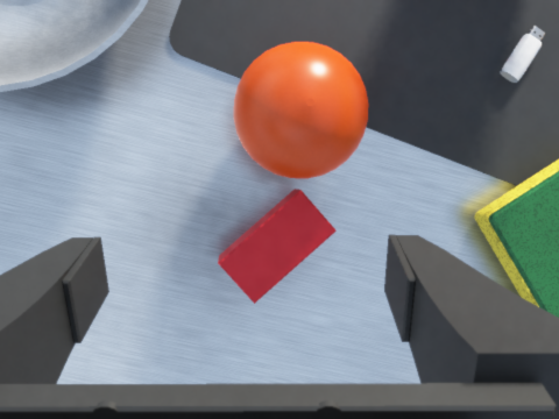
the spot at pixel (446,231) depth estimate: 31.4 cm
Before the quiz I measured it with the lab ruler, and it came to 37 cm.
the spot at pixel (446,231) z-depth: 37 cm
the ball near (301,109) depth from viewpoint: 27.6 cm
